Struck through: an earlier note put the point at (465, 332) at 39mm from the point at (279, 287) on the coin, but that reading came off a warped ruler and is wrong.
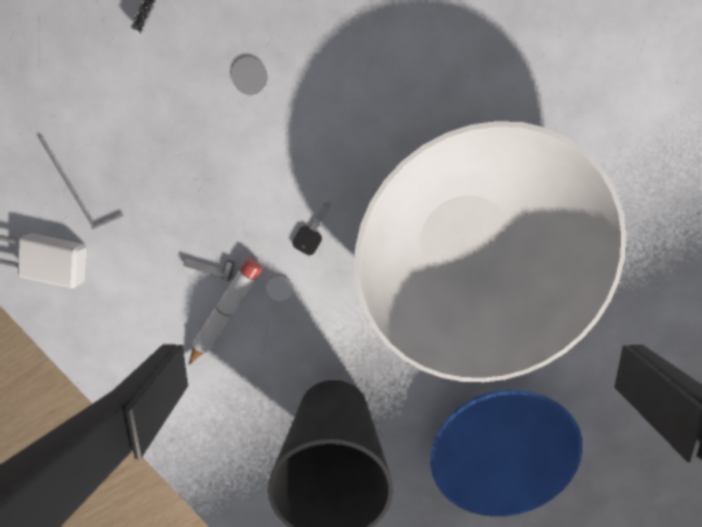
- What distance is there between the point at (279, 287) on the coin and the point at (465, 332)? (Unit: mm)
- 149mm.
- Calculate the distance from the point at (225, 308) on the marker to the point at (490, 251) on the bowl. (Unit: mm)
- 209mm.
